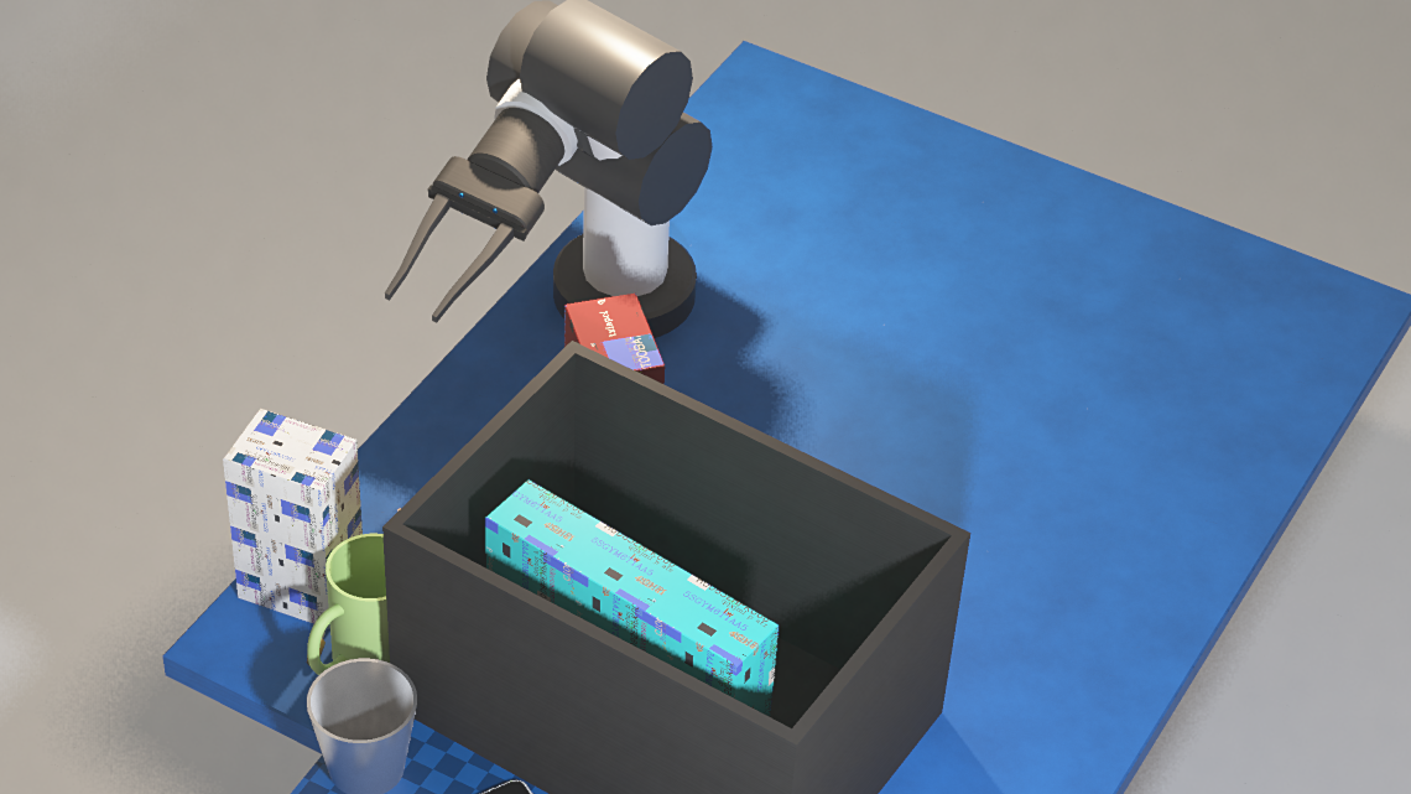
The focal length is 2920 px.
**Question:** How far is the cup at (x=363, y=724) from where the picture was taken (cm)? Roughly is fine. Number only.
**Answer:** 240

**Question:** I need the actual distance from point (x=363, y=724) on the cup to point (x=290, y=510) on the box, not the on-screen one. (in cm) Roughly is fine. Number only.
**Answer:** 19

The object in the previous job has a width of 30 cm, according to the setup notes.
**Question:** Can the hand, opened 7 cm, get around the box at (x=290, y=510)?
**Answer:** No.

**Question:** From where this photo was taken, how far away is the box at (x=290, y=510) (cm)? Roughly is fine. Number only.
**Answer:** 240

